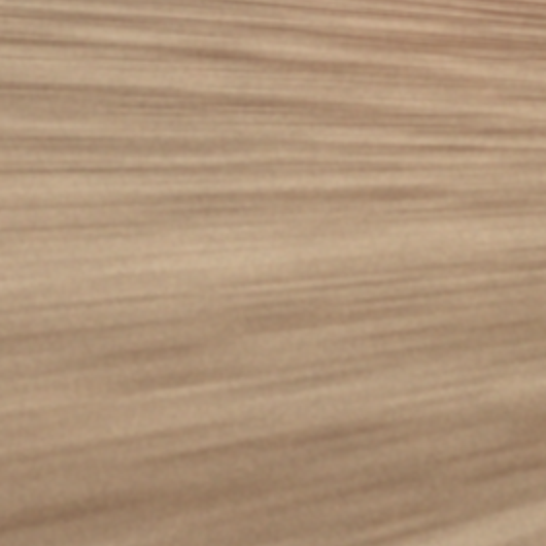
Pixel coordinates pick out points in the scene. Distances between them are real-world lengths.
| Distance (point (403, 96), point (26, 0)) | 9.8 centimetres |
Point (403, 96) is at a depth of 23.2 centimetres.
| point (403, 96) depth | 23.2 centimetres |
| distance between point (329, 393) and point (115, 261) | 4.4 centimetres |
